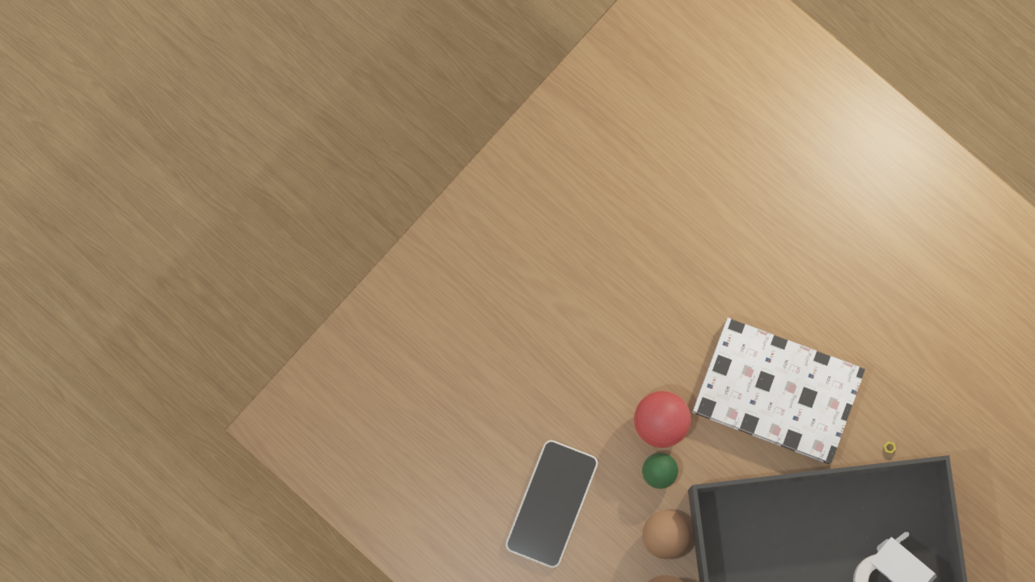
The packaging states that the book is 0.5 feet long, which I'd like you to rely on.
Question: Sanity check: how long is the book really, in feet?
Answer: 0.5 feet

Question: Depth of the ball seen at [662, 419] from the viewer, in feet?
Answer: 8.4 feet

